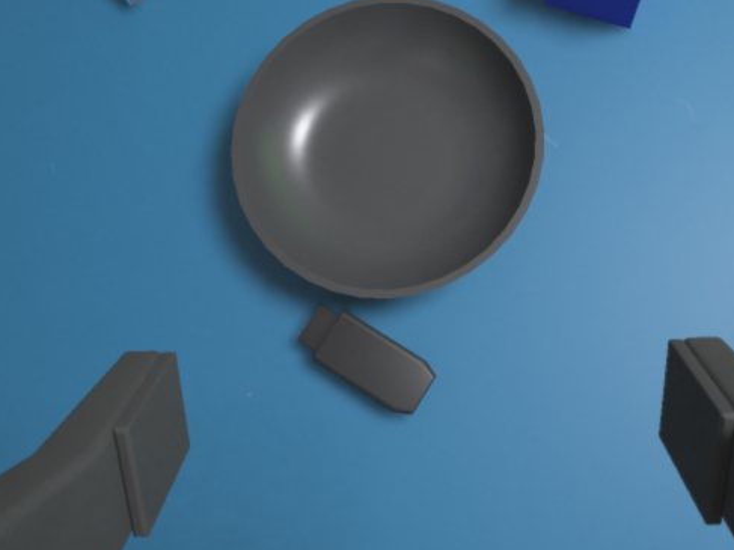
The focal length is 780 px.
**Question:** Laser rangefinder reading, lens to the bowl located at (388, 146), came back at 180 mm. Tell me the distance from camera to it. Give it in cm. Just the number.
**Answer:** 18

